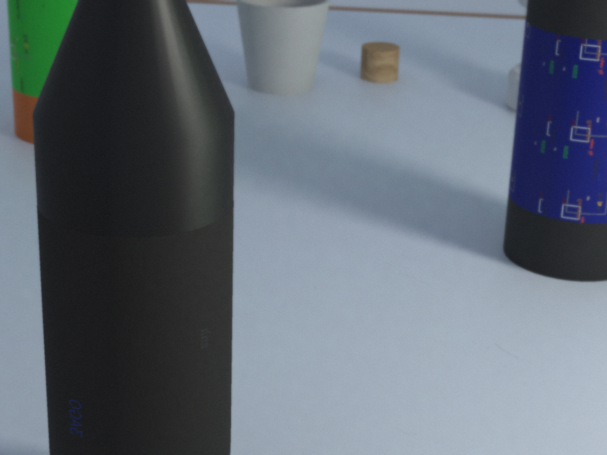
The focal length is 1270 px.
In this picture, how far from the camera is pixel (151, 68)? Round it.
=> 45 cm
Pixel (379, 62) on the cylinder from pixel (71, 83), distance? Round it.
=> 78 cm
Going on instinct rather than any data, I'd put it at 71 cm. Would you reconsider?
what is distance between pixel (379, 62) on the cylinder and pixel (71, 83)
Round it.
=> 78 cm
